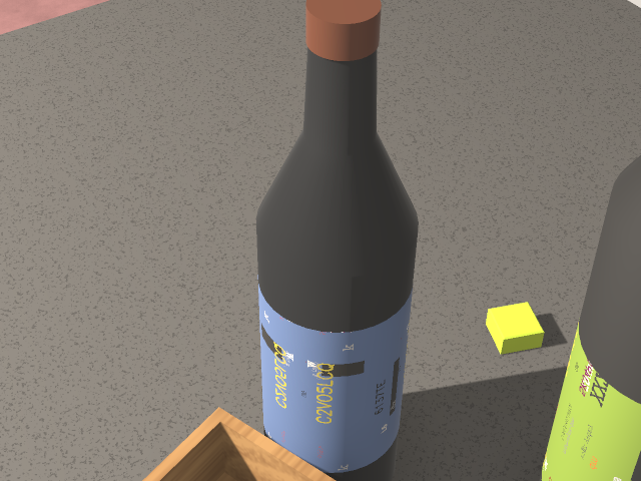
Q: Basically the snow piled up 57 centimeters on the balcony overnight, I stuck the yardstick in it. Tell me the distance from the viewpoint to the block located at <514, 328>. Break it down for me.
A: Physical span ≈ 3.2 cm
Edges: (489, 332), (539, 323)
Apparent span = √((539 - 489)² + (332 - 323)²) = 51 px
Focal length ≈ 1100 px
Depth = focal length × physical span / apparent span = 1100 × 3.2 / 51 = 69.0 cm
